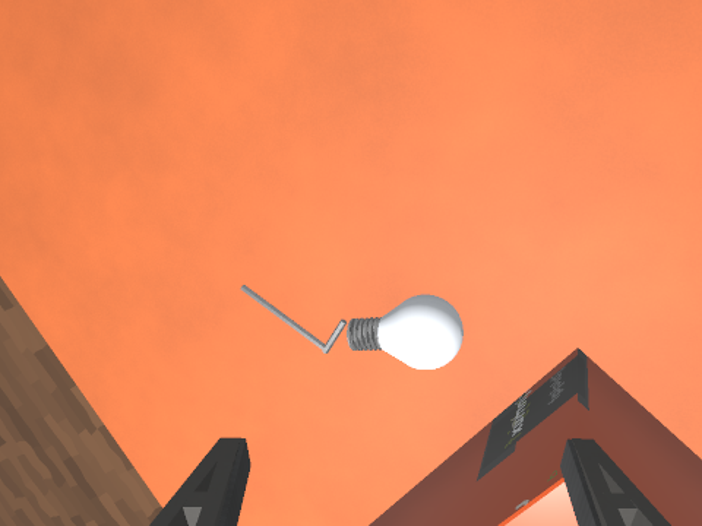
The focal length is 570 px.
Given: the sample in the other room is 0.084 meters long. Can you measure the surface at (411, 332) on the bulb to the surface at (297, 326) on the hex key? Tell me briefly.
My estimate is 0.069 meters.
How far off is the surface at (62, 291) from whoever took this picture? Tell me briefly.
0.315 meters or so.
